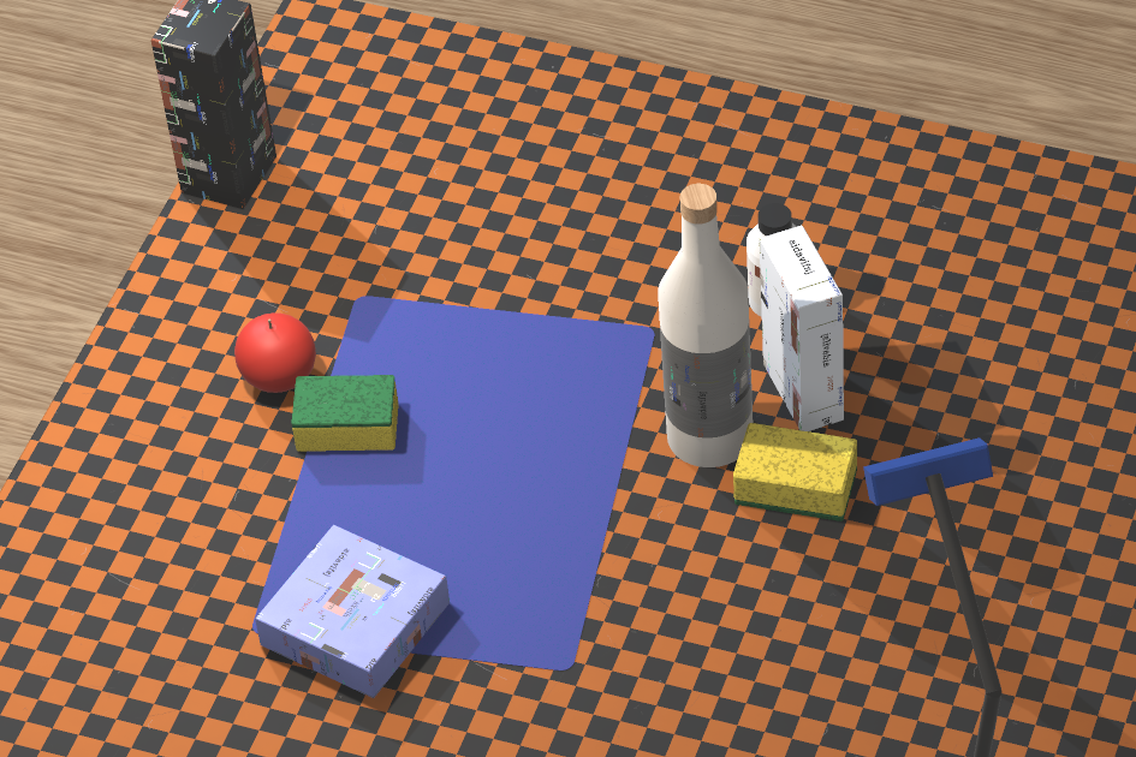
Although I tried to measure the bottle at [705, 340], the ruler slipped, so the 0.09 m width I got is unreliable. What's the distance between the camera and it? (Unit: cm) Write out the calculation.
Actual size ≈ 7.5 cm
Edge pixels: (660, 328), (748, 322)
Size in the image = sqrt((748 - 660)^2 + (328 - 322)^2) = 88 px
Focal length ≈ 3820 px
Depth = focal length * actual size / size in the image = 3820 * 7.5 / 88 = 325.6 cm
